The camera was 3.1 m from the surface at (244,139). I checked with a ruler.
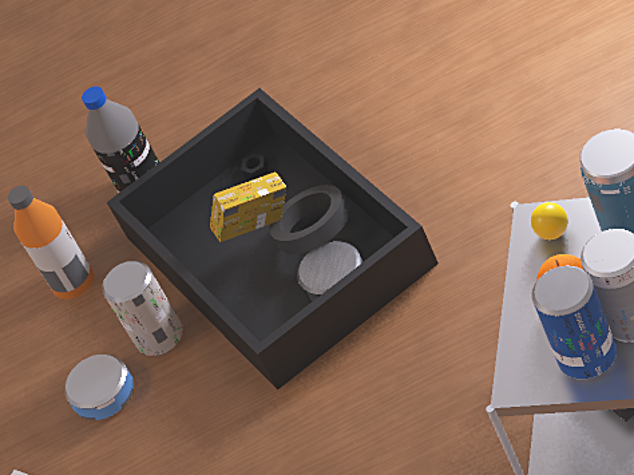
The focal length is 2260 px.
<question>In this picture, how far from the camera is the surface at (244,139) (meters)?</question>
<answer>3.1 m</answer>
